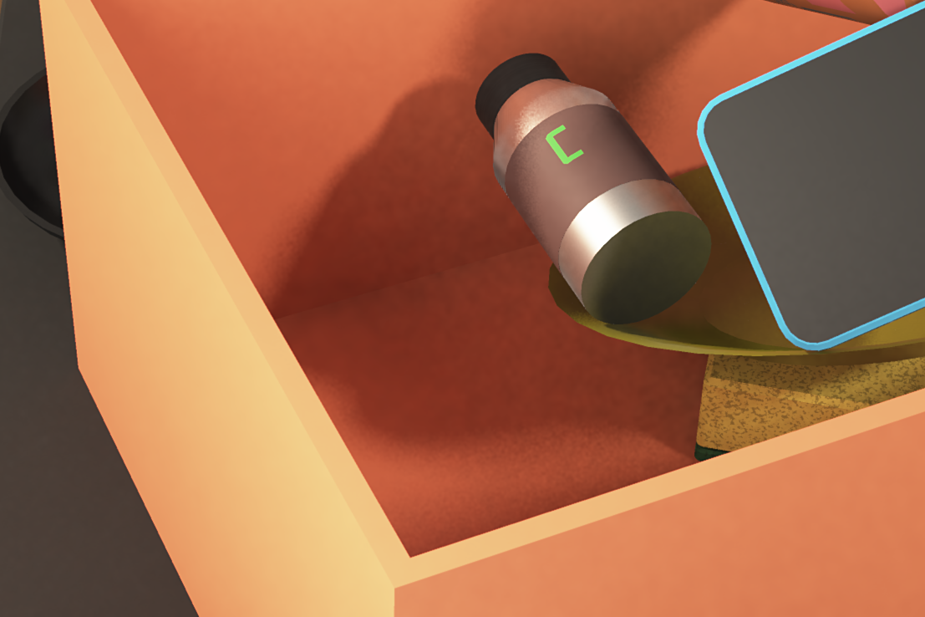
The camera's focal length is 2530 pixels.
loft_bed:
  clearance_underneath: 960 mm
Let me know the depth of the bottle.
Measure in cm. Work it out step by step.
Actual size ≈ 4.2 cm
Edges: (529, 227), (642, 142)
Size in pixels = √((642 - 529)² + (227 - 142)²) = 141 px
Depth = focal length · actual size / size in pixels = 2530 · 4.2 / 141 = 75.4 cm
